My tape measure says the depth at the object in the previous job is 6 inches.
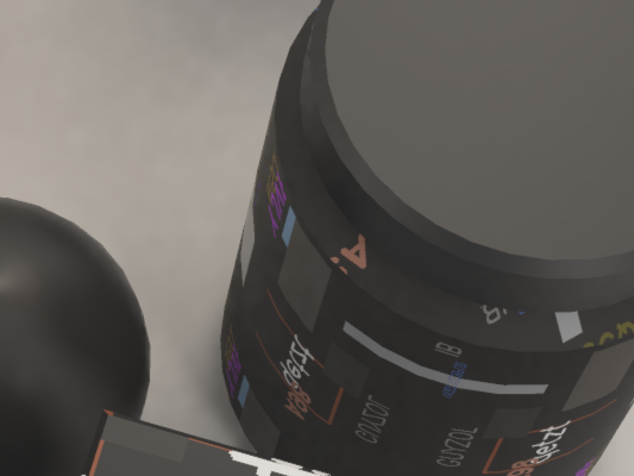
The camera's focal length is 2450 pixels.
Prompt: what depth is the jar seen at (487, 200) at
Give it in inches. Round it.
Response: Around 14 inches.

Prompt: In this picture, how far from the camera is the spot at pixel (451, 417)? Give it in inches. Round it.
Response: Around 15 inches.

